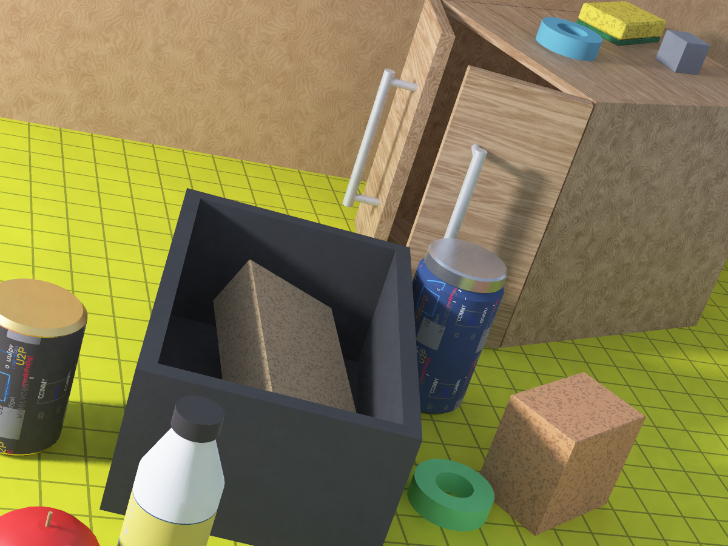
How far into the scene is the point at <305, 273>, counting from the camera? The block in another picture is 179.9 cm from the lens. approx. 121.7 cm
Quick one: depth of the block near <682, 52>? approx. 141.5 cm
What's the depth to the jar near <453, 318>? approx. 116.9 cm
